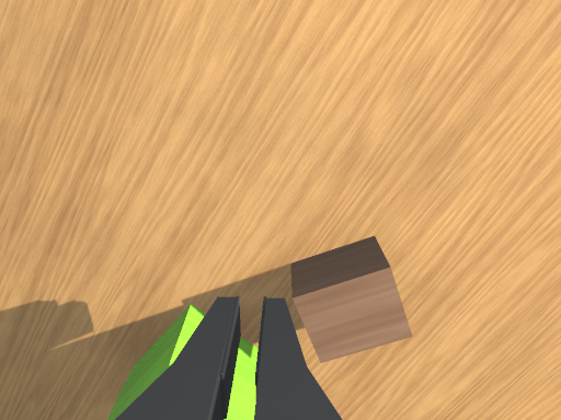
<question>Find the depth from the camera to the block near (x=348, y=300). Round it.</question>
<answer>0.13 m</answer>
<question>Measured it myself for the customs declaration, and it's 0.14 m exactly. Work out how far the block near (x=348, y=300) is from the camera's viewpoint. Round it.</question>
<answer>0.14 m</answer>
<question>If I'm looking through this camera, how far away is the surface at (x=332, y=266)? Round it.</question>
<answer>0.15 m</answer>
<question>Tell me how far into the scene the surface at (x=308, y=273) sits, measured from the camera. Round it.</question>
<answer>0.15 m</answer>
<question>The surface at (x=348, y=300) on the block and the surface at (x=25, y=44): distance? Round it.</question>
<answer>0.14 m</answer>
